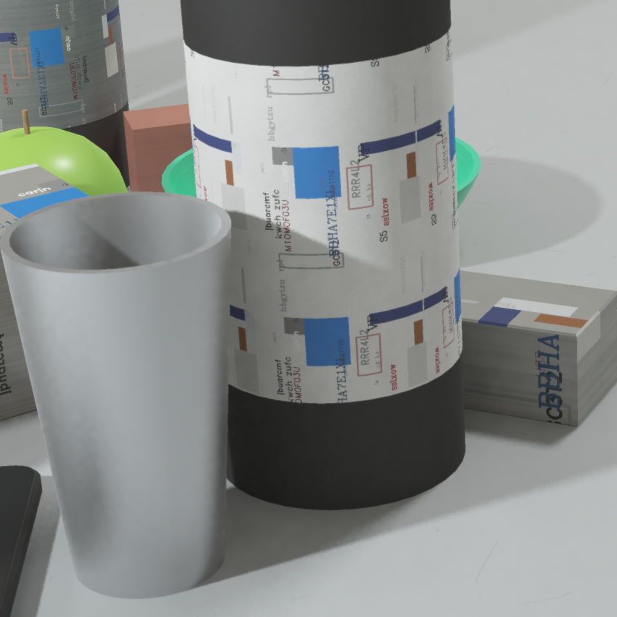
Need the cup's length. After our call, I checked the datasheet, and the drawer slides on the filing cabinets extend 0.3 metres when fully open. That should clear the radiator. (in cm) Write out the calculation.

Distance from the camera ≈ 65.0 cm
Edge pixels: (115, 193), (115, 597)
Apparent span = 597 − 193 = 404 px
Focal length ≈ 2050 px
Physical span = distance from the camera × apparent span ÷ focal length = 65.0 × 404 ÷ 2050 = 12.8 cm
